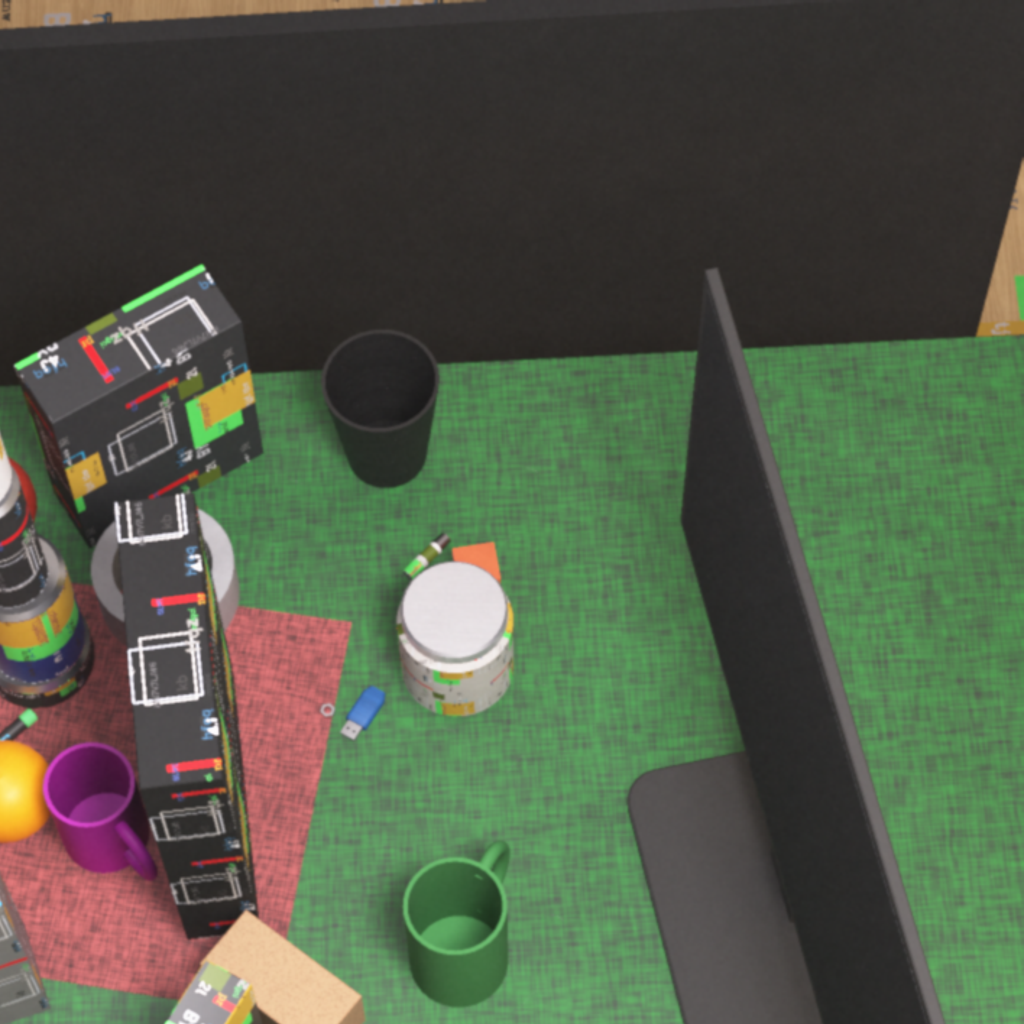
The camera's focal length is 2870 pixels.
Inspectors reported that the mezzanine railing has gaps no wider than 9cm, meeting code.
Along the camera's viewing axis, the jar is 205cm out.
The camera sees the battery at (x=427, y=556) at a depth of 218cm.
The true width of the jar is 8cm.
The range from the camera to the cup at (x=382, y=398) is 222cm.
